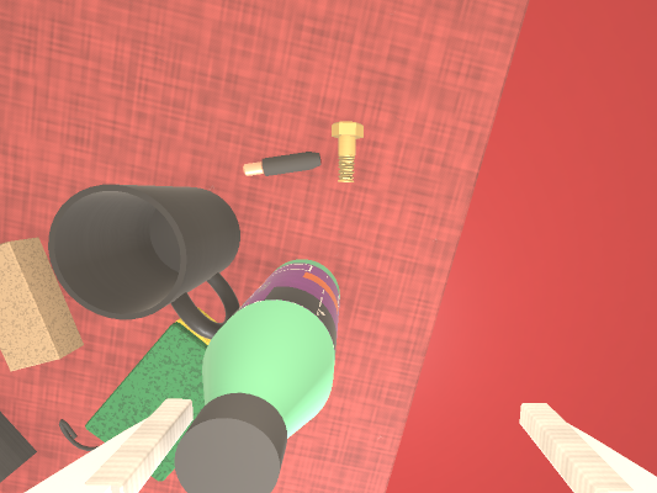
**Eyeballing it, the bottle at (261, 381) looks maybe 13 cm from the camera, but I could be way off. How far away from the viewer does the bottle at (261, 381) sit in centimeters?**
Roughly 12.3 cm from the viewpoint.

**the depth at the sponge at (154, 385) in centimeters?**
It's about 25 cm away.

